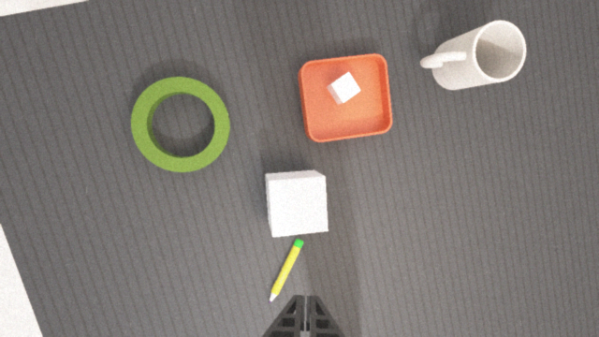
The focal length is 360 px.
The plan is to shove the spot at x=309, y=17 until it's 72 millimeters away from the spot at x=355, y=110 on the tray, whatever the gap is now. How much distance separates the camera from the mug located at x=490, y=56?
About 452 millimeters

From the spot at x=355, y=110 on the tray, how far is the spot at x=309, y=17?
About 130 millimeters

